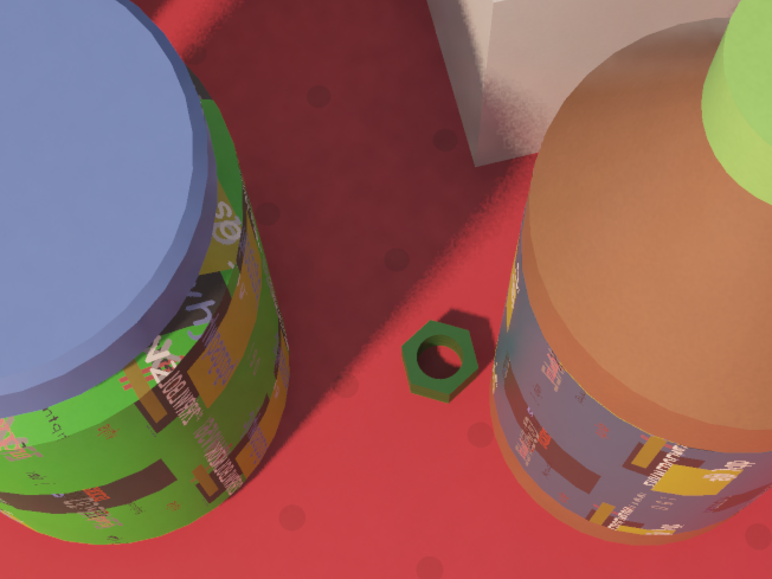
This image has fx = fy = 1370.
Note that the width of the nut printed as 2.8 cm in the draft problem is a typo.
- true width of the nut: 1.6 cm
